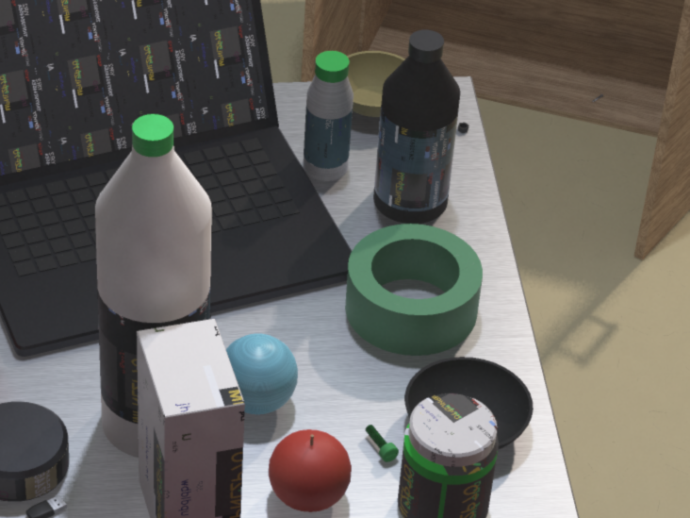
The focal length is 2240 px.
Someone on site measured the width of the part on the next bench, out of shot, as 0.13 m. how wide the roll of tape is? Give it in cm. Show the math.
Depth ~ 189.8 cm
Endpoints: (347, 283), (479, 295)
Span in the image = sqrt((479 - 347)**2 + (295 - 283)**2) = 133 px
True span = depth * span in the image / focal length = 189.8 * 133 / 2240 = 11.3 cm
